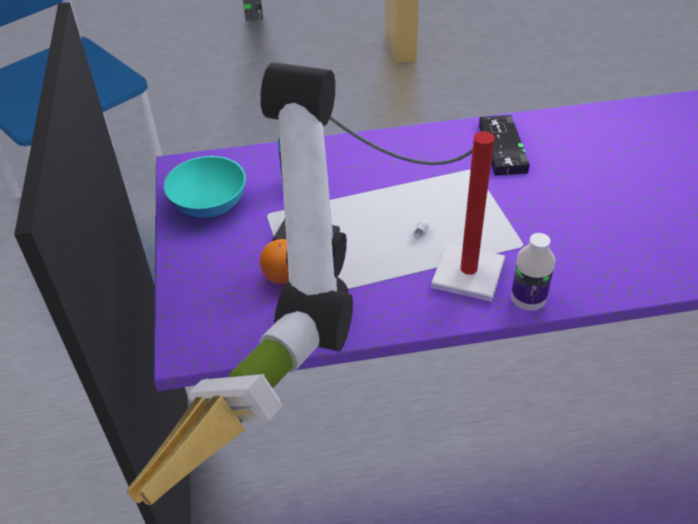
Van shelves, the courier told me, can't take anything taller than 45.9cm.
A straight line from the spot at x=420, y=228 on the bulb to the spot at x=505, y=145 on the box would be 29cm long.
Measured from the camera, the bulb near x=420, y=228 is 139.8cm away.
